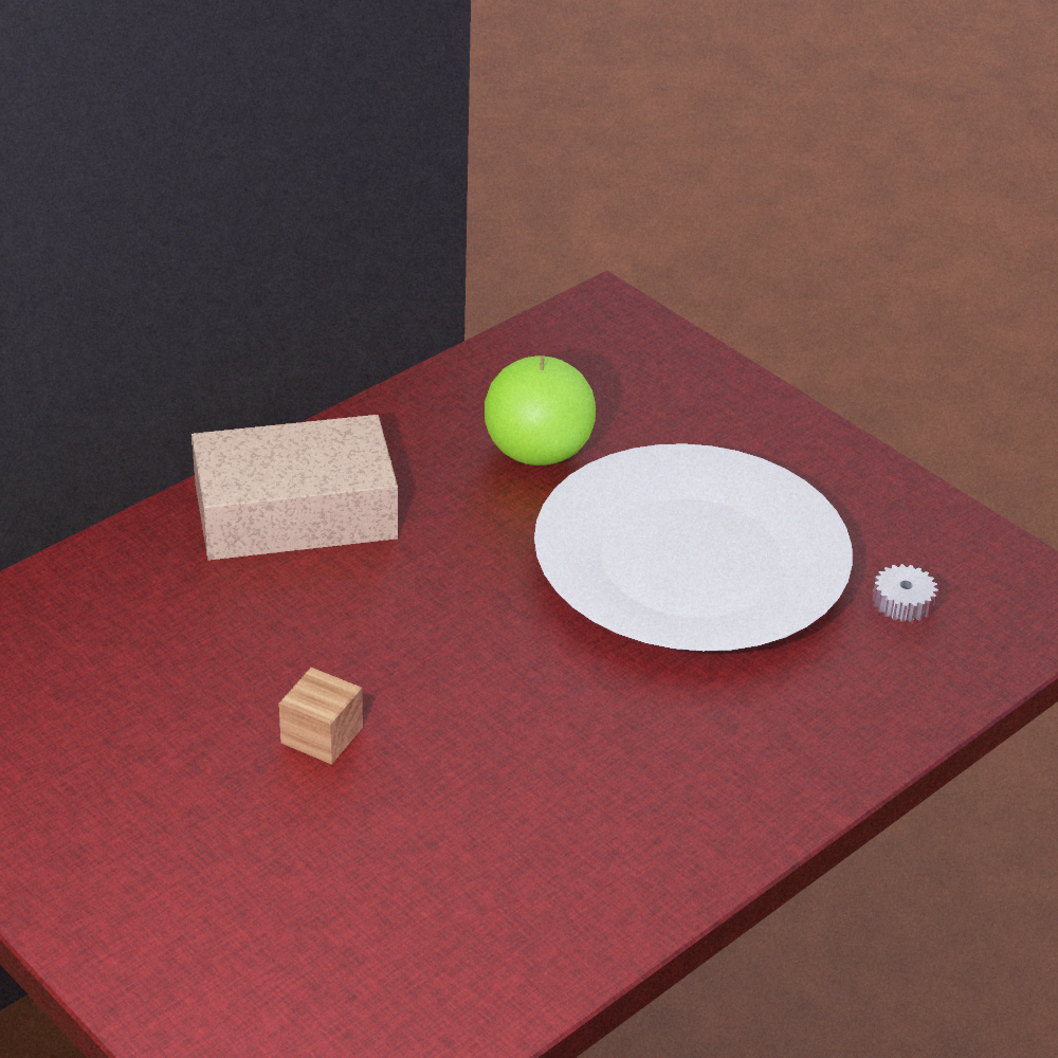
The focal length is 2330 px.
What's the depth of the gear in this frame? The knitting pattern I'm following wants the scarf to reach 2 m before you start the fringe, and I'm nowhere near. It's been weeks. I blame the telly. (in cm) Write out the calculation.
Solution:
Real span ~ 4.0 cm
Opposite edges: (874, 588), (935, 598)
Span in the image = sqrt((935 - 874)**2 + (598 - 588)**2) = 62 px
Distance from the camera = focal length * real span / span in the image = 2330 * 4.0 / 62 = 150.3 cm
